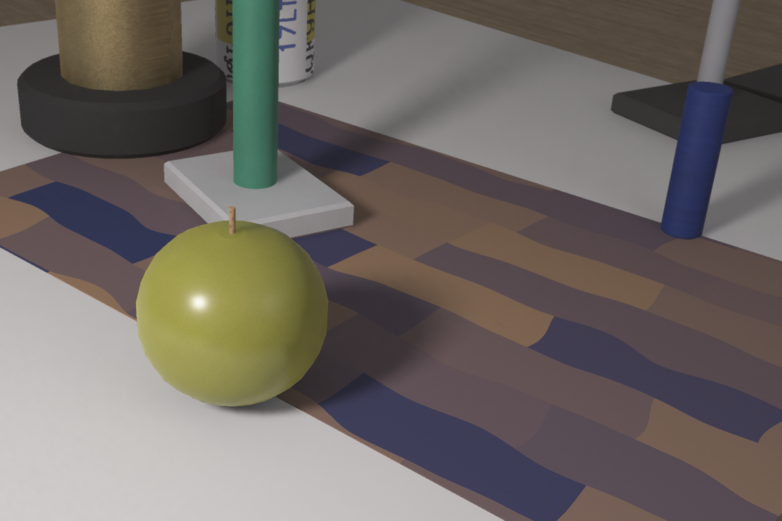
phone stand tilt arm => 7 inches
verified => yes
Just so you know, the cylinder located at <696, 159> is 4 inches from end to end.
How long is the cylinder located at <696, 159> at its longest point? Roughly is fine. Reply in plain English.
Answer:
4 inches.
